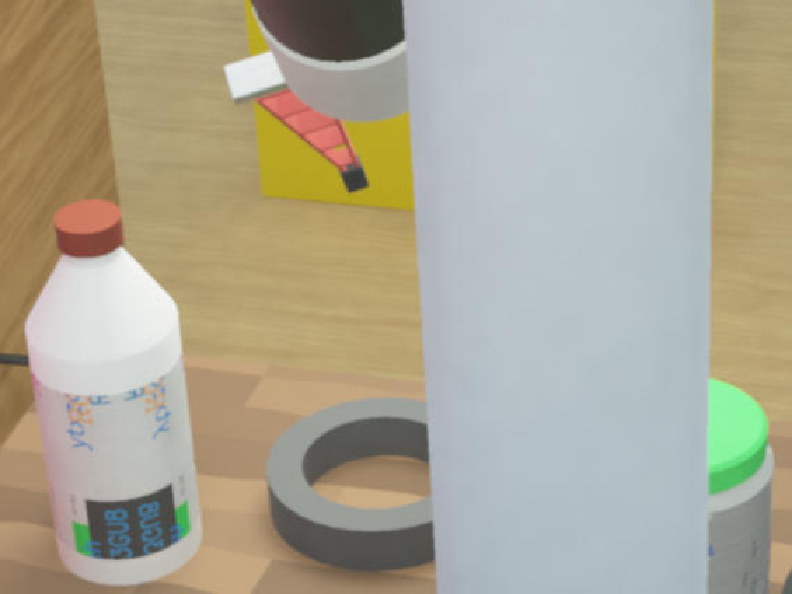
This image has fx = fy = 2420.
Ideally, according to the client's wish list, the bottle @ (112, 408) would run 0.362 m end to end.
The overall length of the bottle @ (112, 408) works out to 0.189 m.
